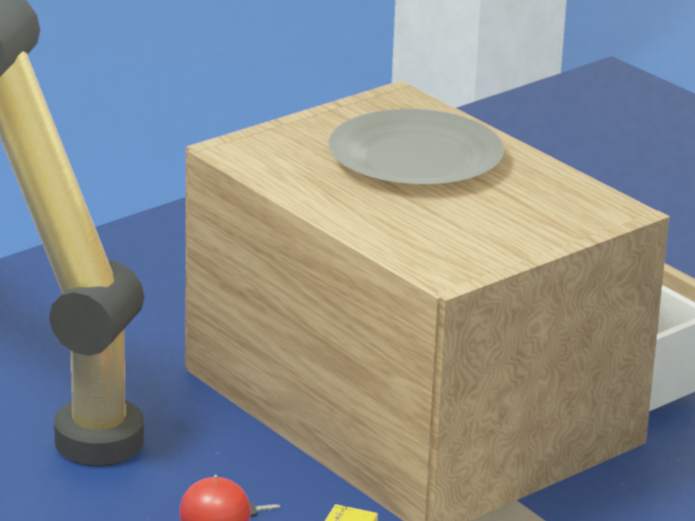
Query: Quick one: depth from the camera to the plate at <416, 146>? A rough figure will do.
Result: That's 272 cm.
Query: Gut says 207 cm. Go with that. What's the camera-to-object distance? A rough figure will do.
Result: Roughly 272 cm.
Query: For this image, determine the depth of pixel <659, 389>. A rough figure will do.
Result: About 275 cm from the camera.
